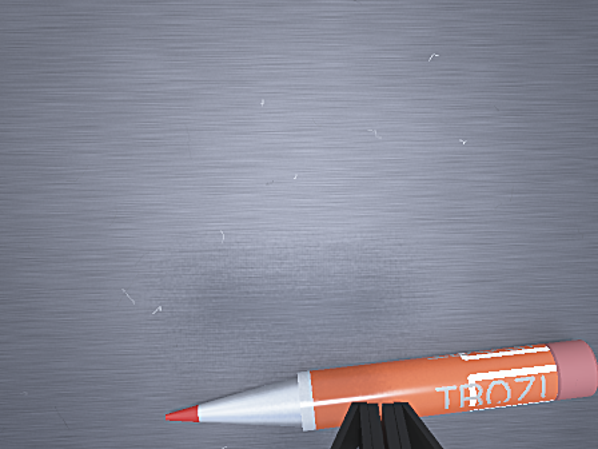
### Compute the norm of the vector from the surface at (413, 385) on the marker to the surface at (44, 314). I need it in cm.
12.3 centimeters

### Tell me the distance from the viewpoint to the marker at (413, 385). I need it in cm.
20.7 centimeters

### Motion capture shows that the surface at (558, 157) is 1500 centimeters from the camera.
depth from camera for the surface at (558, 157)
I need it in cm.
Roughly 22.5 centimeters. The 1500 centimeters figure must have the wrong number or unit.

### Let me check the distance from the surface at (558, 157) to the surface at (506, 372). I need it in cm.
7.6 centimeters

